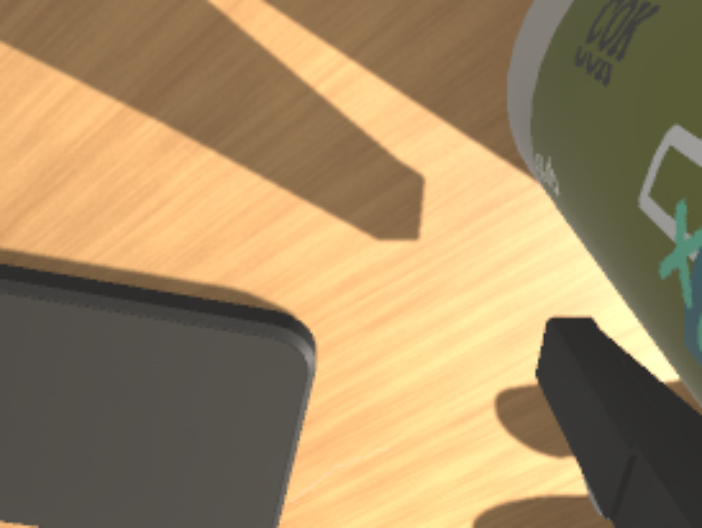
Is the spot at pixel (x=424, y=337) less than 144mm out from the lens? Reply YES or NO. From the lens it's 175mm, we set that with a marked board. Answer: NO.
